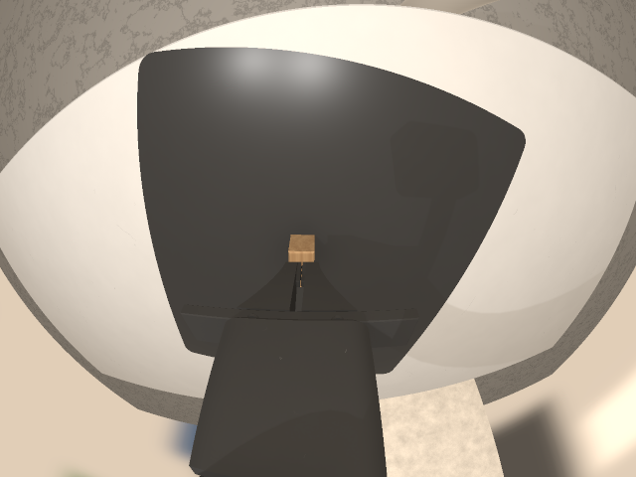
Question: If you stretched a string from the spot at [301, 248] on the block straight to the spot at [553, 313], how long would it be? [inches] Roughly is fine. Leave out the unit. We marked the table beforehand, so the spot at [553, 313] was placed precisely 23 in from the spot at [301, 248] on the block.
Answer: 23

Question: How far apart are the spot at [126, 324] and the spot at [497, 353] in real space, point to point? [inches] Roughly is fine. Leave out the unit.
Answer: 31

